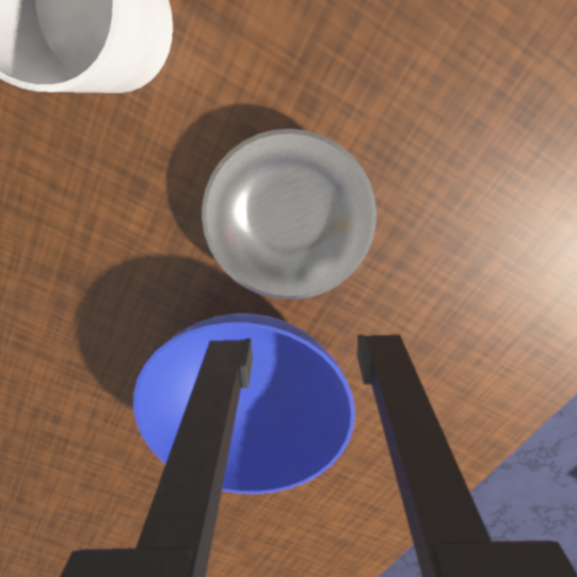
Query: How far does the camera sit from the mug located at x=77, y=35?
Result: Roughly 267 mm.
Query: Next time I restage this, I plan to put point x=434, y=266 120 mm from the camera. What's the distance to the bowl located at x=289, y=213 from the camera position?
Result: Looks like 315 mm.
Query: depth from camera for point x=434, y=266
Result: 334 mm.
